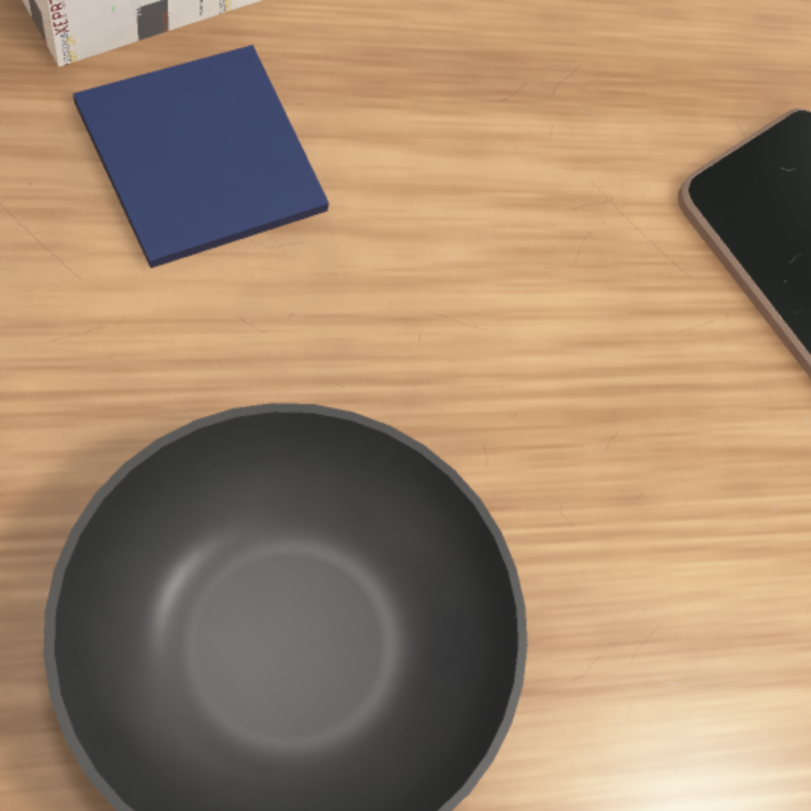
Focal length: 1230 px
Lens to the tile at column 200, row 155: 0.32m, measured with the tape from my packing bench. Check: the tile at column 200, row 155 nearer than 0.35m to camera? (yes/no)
yes
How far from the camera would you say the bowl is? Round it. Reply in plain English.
Depth: 0.3m.
